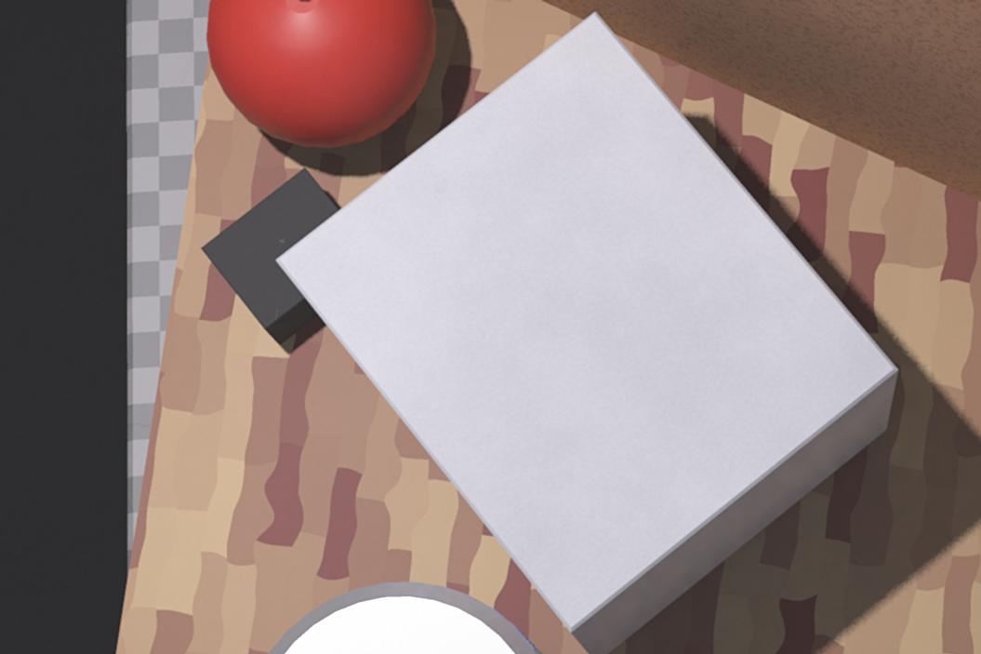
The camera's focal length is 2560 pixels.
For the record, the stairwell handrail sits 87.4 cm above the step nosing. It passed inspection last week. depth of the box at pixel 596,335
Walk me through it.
Real size ≈ 10.0 cm
Opposite edges: (435, 461), (757, 204)
Apparent size = √((757 - 435)² + (461 - 204)²) = 412 px
Distance from the camera = focal length × real size / apparent size = 2560 × 10.0 / 412 = 62.1 cm
